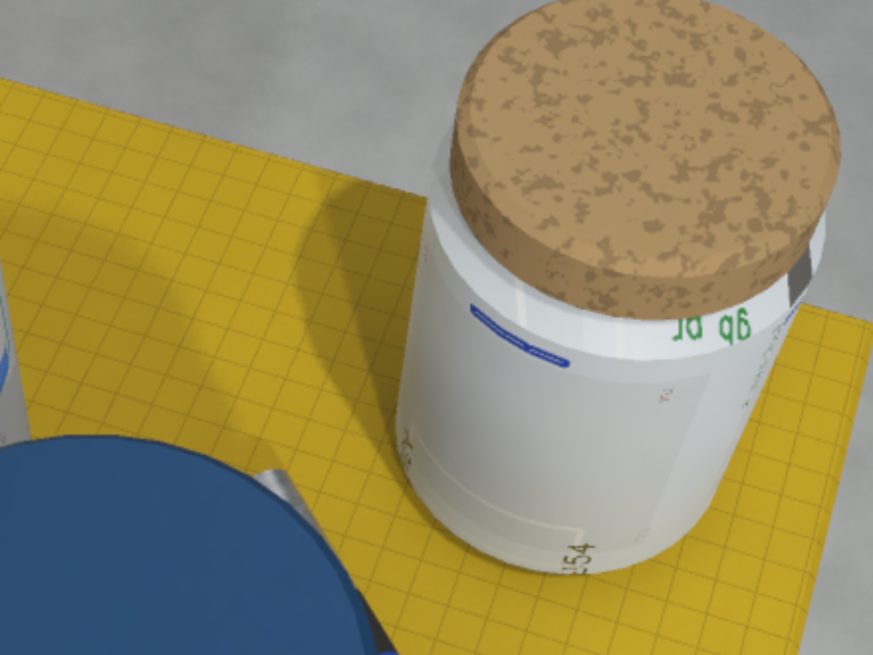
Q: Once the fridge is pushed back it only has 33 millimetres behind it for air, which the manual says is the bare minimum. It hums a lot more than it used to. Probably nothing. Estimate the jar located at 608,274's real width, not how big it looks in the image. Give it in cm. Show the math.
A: Distance ≈ 30.4 cm
Edges: (424, 214), (781, 347)
Size in the image = sqrt((781 - 424)^2 + (347 - 214)^2) = 381 px
Focal length ≈ 1790 px
Real size = distance * size in the image / focal length = 30.4 * 381 / 1790 = 6.5 cm
